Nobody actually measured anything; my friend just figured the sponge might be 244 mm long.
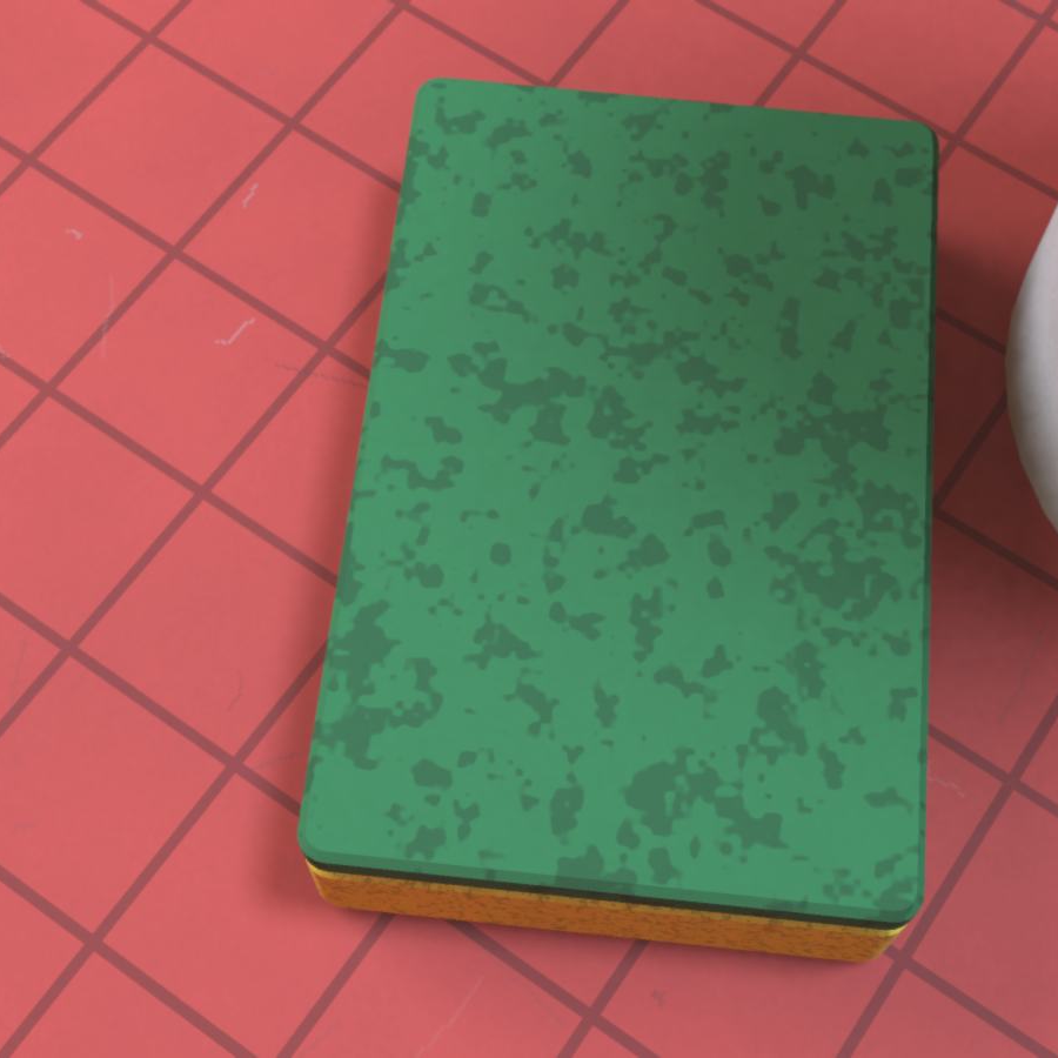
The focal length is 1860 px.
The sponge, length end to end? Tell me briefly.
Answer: 105 mm.
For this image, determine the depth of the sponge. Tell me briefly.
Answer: Its depth is about 215 mm.
